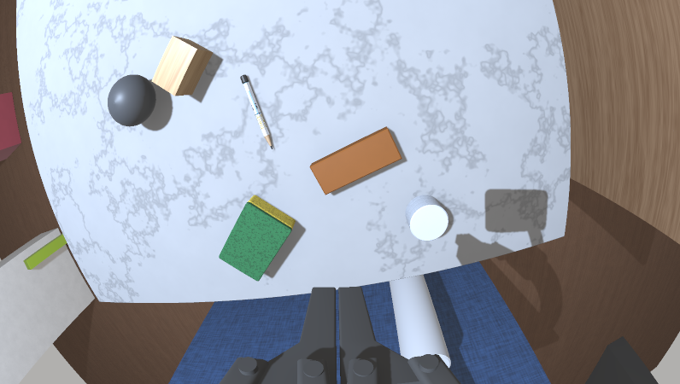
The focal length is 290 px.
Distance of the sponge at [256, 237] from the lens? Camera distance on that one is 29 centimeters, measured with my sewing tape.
29 centimeters
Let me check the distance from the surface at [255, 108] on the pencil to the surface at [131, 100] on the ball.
about 13 centimeters
